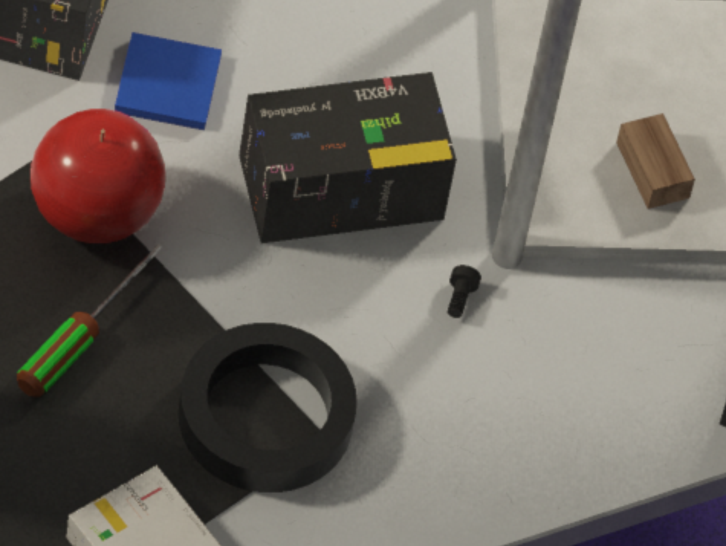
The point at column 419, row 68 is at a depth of 3.38 m.
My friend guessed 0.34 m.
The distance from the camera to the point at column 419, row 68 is 3.38 m.
